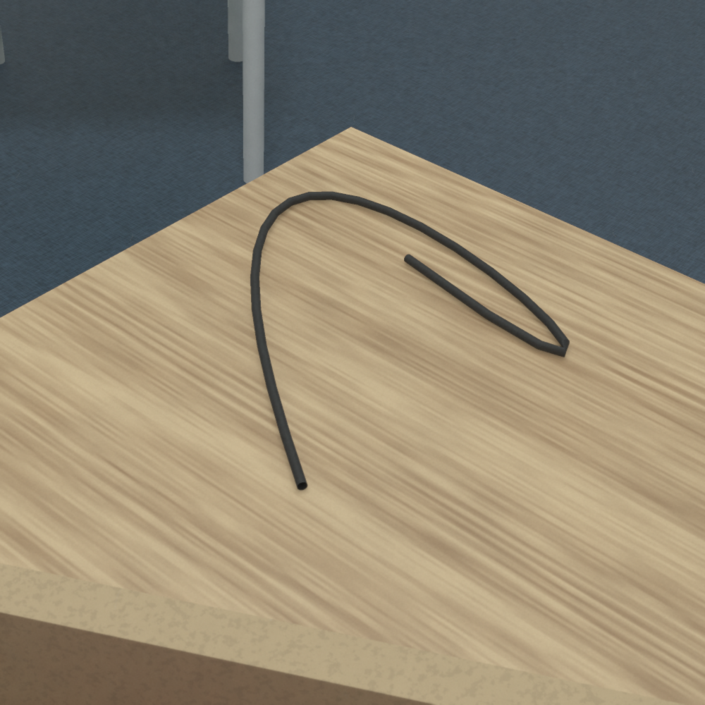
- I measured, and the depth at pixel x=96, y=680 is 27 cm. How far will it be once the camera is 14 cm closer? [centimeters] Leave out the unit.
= 13
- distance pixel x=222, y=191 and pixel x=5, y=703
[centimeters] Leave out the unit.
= 152
